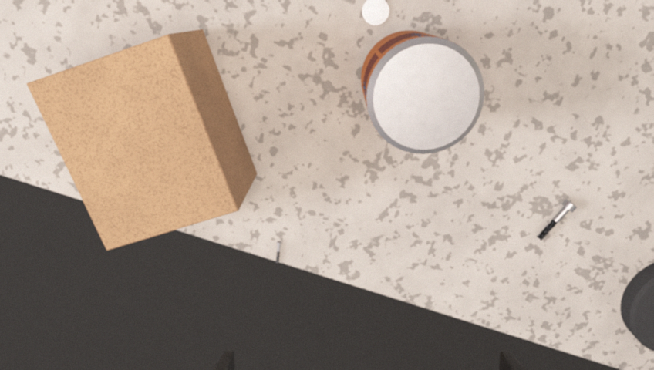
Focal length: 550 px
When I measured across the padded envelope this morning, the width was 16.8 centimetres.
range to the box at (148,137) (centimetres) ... 37.1
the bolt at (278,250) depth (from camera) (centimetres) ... 49.2
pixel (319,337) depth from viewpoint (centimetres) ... 150.4
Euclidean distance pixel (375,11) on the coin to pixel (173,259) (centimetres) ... 115.4
